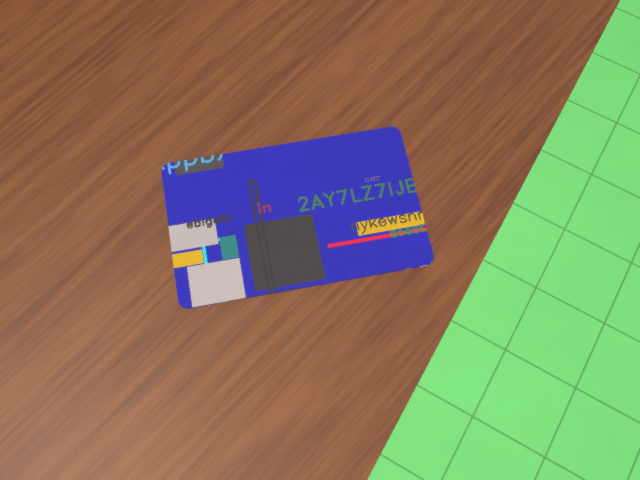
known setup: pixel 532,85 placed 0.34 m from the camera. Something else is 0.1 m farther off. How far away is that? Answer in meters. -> 0.44 m.
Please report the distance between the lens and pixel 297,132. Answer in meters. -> Roughly 0.329 m.
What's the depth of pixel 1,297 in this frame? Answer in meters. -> Roughly 0.299 m.
